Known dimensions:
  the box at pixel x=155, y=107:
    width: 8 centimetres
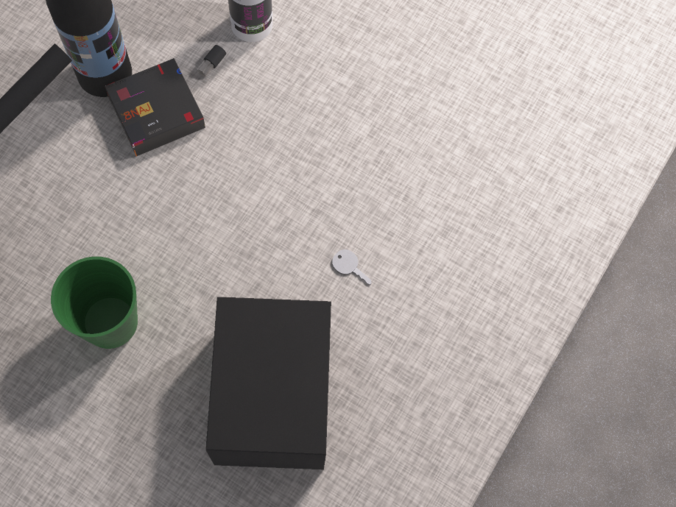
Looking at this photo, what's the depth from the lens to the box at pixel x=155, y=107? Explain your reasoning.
True span ~ 8.0 cm (from the question)
Opposite edges: (120, 121), (190, 92)
Span in the image = sqrt((190 - 120)**2 + (121 - 92)**2) = 76 px
Focal length ~ 970 px
Distance = focal length * true span / span in the image = 970 * 8.0 / 76 = 102.1 cm
